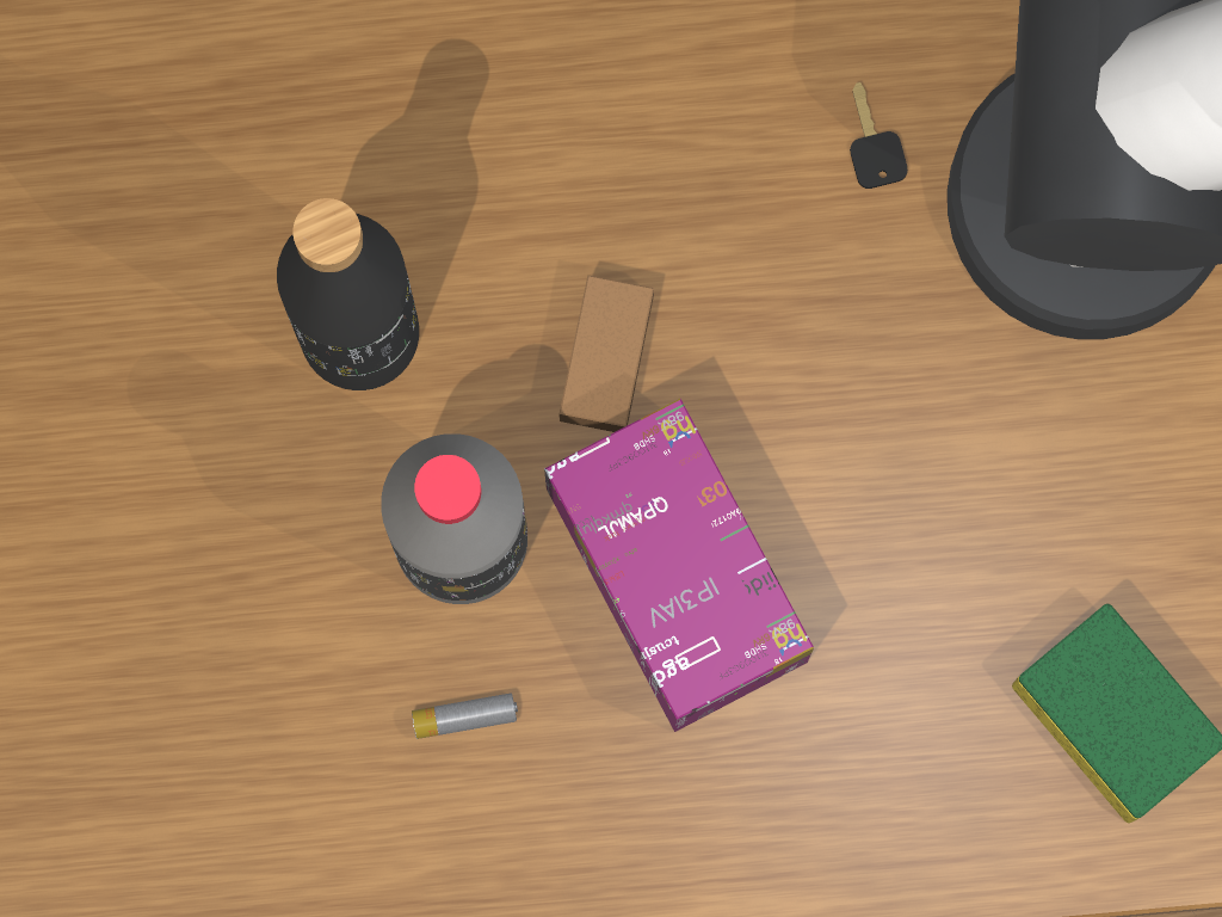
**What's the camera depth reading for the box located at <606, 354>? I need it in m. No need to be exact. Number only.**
2

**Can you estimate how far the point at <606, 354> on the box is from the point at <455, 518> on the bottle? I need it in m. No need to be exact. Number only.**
0.2

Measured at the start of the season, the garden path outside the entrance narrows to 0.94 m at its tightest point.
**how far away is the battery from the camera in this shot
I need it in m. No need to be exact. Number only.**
1.9

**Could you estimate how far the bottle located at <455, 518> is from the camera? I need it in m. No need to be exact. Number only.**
1.8

